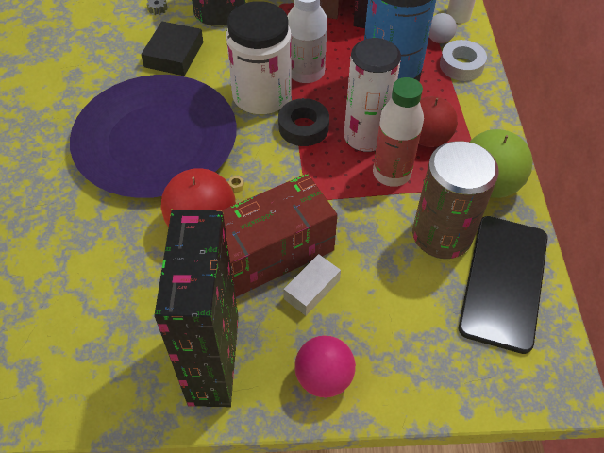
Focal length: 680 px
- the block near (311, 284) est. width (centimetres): 3.4
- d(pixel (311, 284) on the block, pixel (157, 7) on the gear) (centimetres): 49.8
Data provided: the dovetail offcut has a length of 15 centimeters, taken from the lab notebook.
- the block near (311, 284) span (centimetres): 5.9
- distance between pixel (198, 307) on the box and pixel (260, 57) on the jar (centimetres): 37.3
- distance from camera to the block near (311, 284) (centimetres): 68.4
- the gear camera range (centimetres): 94.6
